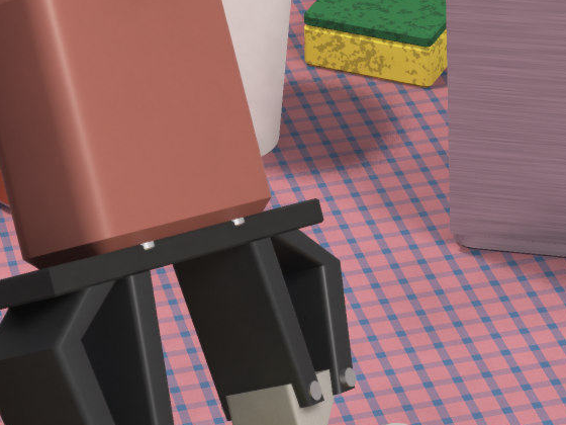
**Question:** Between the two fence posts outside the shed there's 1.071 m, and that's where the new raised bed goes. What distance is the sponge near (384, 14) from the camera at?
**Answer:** 1.076 m

